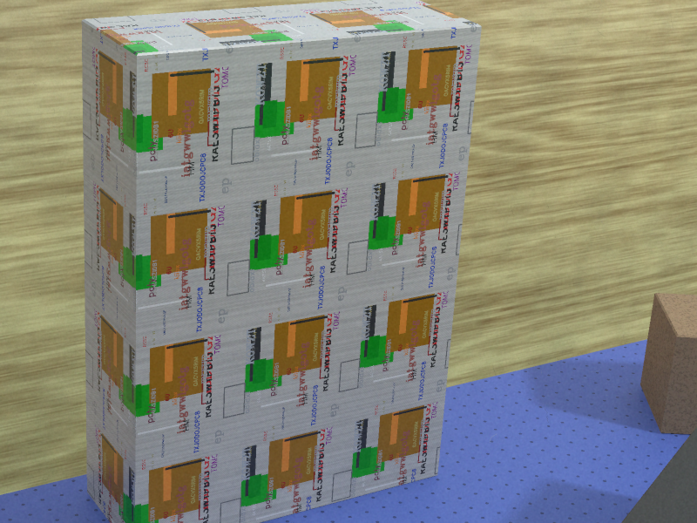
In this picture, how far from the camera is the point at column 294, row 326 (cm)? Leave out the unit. 63.3
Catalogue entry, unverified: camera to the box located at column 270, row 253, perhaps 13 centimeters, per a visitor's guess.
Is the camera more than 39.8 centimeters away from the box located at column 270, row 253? Yes.
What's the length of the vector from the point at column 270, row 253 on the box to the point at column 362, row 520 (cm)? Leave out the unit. 14.5
